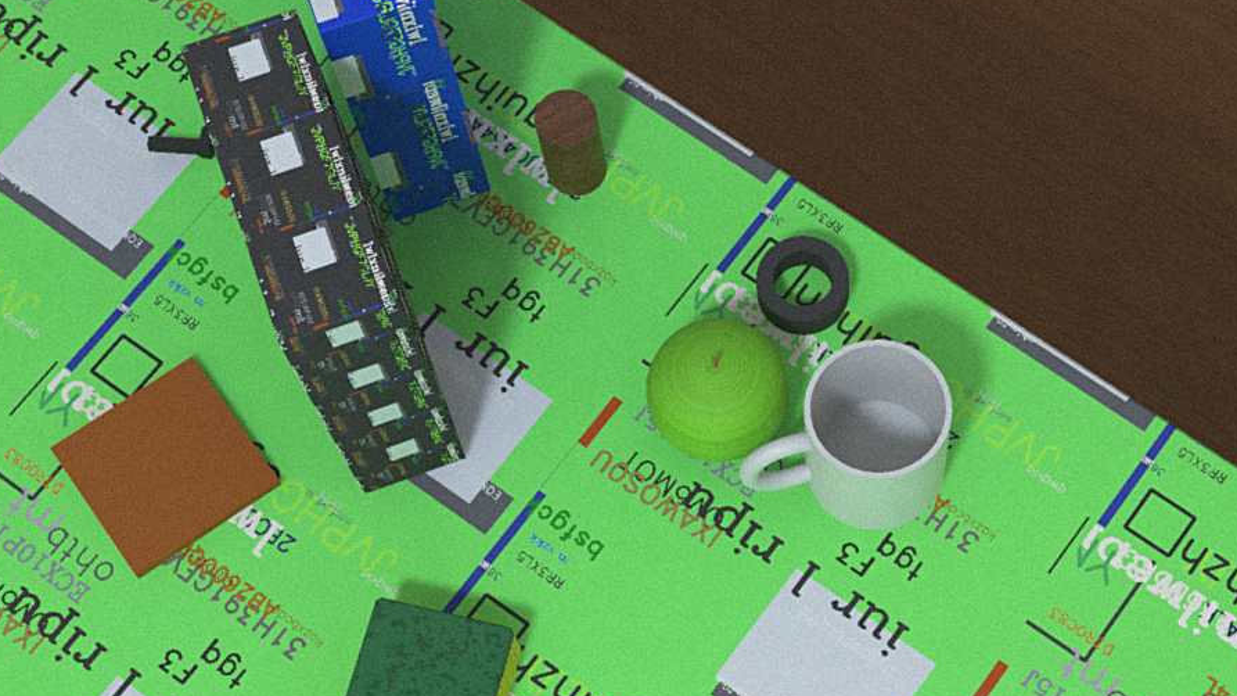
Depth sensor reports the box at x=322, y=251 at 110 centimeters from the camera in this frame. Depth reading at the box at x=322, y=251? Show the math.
Distance from the camera = 110.0 cm (as stated)
So the depth is 110.0 cm.
